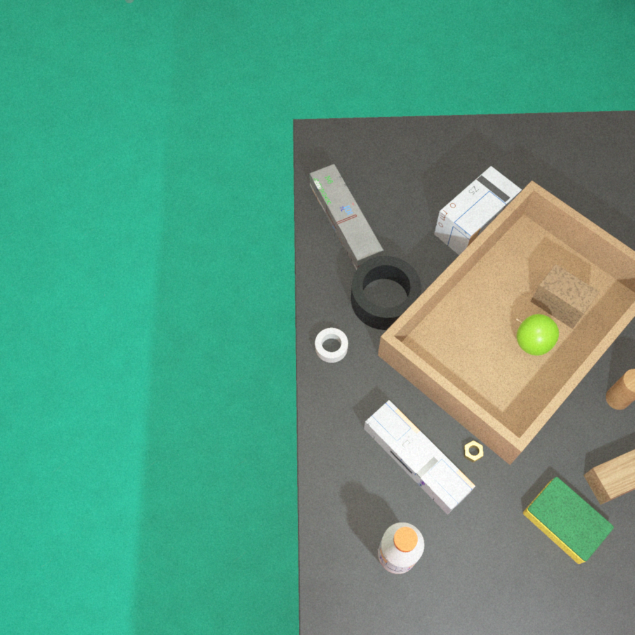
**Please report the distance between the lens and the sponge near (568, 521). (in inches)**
42.2

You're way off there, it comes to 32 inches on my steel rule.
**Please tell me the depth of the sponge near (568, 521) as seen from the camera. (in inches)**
32

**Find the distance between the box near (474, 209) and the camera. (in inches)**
37.1

